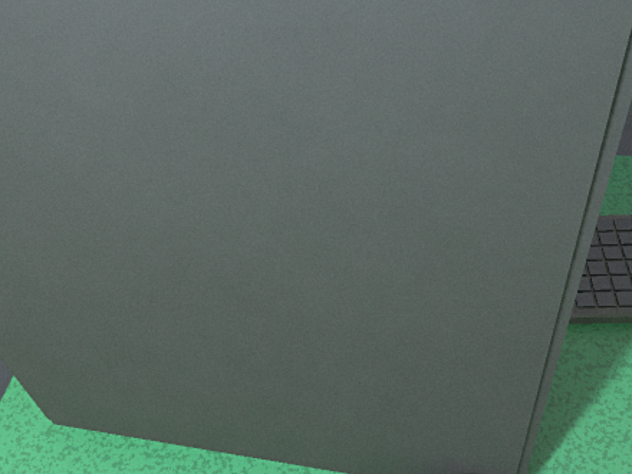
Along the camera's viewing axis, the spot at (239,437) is 23.9 inches out.
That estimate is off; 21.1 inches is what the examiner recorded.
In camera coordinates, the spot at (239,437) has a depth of 21.1 inches.
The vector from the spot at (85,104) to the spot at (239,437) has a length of 12.2 inches.
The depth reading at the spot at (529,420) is 16.9 inches.
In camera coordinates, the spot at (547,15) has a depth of 9.2 inches.
